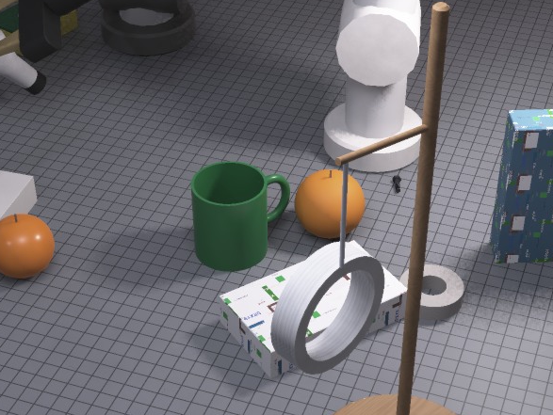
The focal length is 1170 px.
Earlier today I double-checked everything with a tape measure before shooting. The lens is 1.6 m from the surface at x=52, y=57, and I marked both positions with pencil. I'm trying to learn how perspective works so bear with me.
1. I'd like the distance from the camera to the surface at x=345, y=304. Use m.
0.878 m
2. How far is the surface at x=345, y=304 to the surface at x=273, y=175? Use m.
0.388 m
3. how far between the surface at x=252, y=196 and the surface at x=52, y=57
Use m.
0.479 m
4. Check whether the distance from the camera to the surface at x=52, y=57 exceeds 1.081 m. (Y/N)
Y
